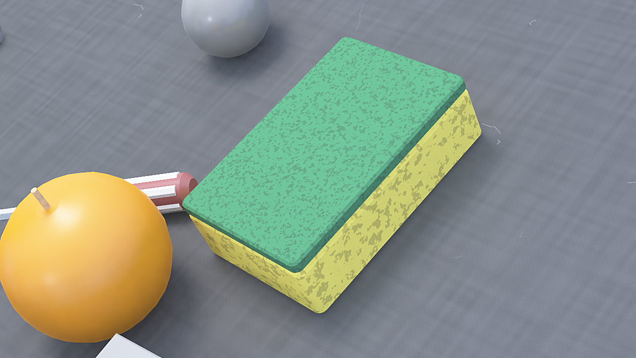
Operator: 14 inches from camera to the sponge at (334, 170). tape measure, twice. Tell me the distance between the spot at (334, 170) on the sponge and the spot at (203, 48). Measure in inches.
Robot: 4.5 inches
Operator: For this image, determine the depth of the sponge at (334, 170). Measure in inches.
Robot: 14 inches
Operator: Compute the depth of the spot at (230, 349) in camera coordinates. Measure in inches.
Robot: 14.1 inches
